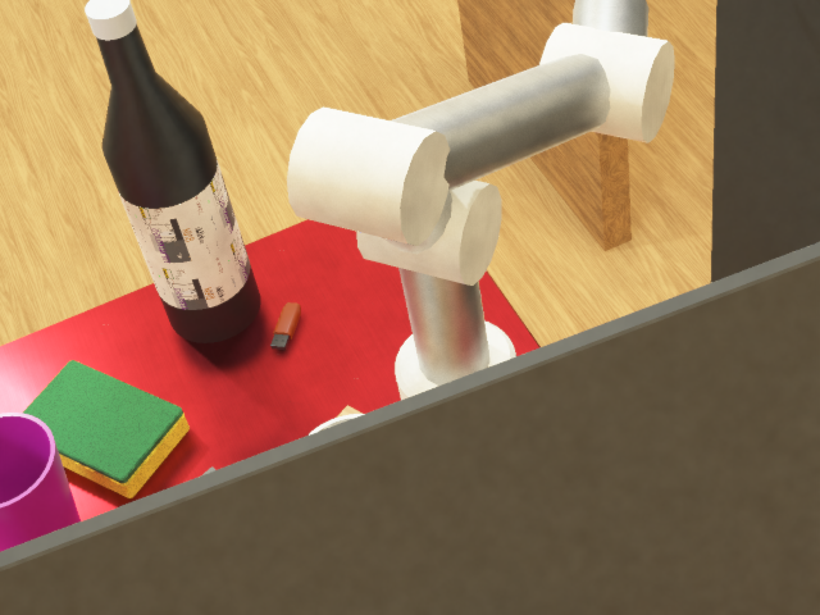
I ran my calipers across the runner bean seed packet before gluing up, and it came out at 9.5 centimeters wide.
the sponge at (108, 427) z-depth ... 108.7 centimeters
